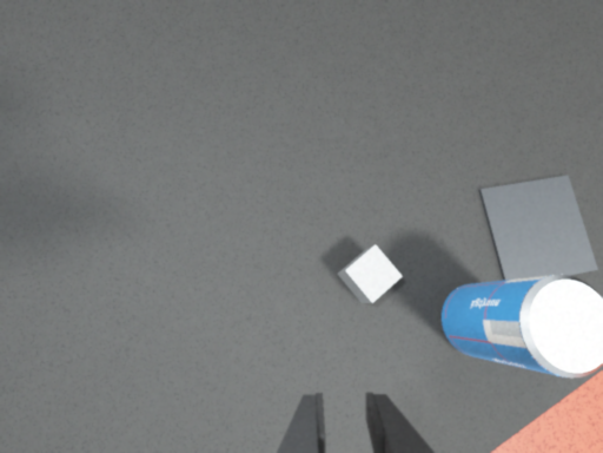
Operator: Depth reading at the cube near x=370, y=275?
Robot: 0.34 m
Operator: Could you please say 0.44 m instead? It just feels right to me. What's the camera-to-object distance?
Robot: 0.34 m
